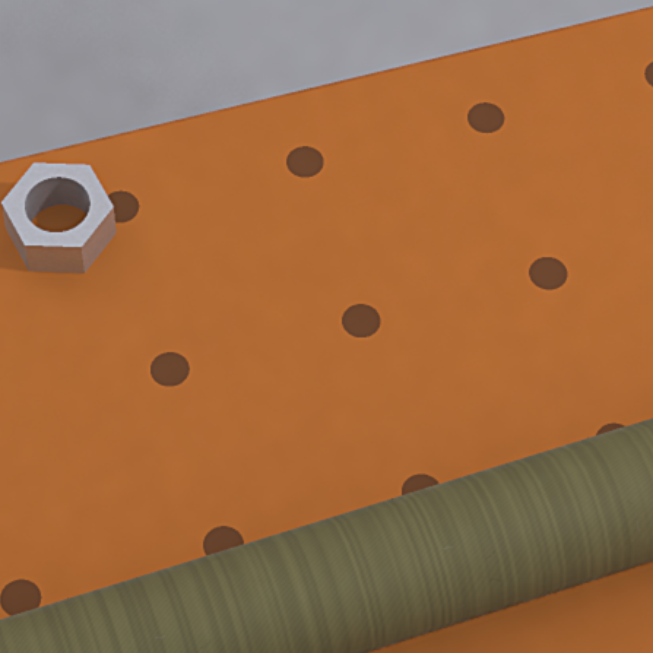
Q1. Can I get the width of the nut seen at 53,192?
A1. 22 millimetres.

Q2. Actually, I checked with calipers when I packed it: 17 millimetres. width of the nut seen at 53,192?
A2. 17 millimetres.

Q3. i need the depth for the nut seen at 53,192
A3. 407 millimetres.

